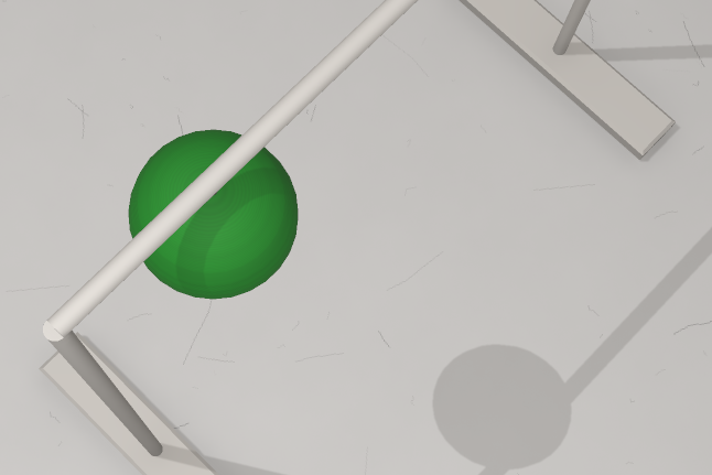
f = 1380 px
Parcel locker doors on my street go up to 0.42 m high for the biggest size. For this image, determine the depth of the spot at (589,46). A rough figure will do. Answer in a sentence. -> The depth at the spot at (589,46) is 0.84 m.
